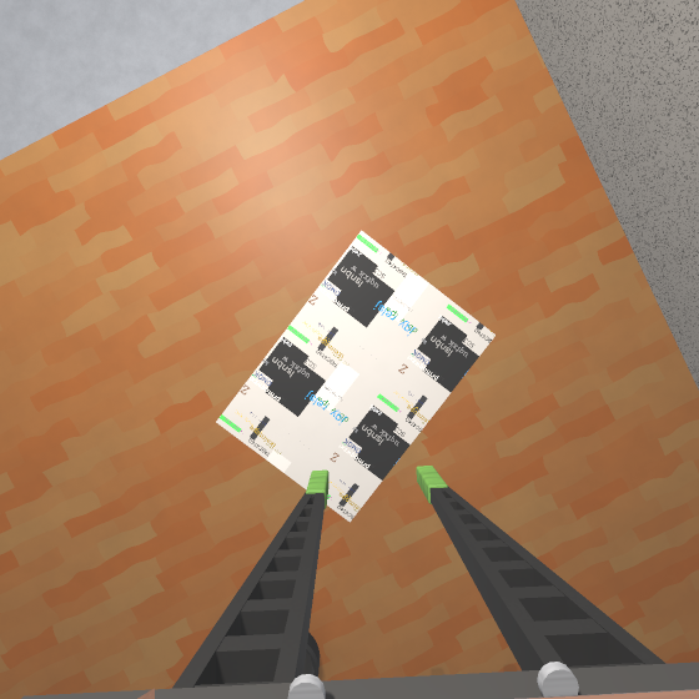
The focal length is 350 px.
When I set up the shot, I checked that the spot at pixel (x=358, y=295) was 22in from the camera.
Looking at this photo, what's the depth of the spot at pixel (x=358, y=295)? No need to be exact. That's 22in.
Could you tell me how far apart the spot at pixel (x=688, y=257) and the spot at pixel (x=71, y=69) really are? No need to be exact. It comes to 91in.
